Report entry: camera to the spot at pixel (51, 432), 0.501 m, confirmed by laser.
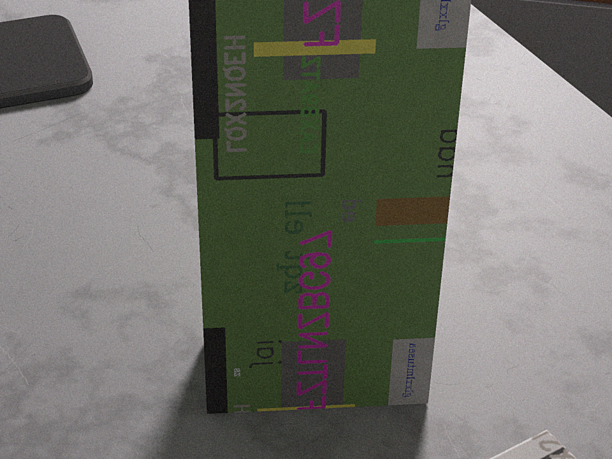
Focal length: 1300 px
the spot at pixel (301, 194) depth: 0.445 m
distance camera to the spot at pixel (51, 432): 0.501 m
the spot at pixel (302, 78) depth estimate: 0.416 m
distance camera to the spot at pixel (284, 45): 0.408 m
